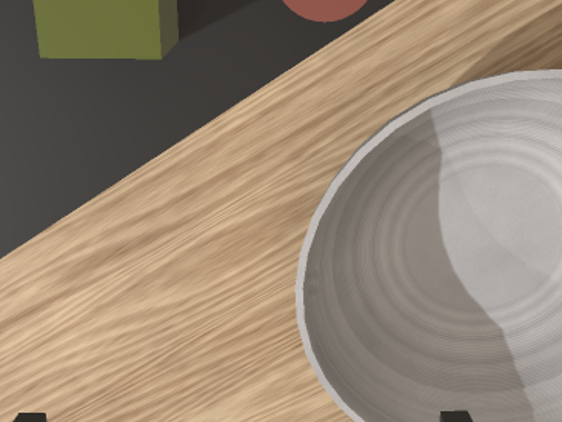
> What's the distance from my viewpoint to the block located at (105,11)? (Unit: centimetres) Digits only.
21.7
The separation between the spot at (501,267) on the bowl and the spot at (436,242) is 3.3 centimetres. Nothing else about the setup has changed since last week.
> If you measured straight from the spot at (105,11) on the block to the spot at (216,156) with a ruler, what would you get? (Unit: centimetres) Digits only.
8.4
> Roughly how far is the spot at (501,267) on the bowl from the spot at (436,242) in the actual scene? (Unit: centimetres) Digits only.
3.3
